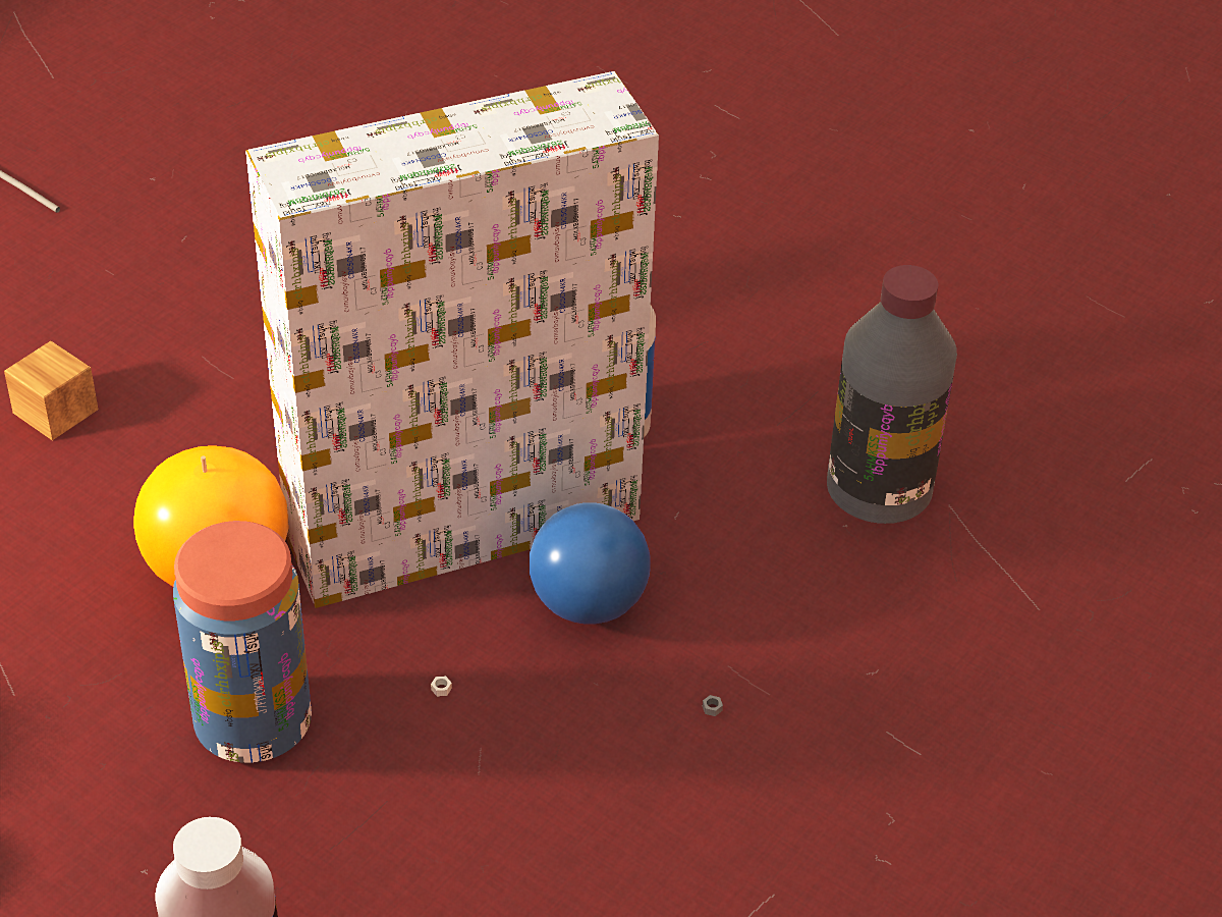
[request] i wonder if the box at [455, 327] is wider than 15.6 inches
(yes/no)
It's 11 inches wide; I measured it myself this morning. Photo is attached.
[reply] no
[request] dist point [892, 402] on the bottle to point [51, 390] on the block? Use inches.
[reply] I get 26.6 inches.
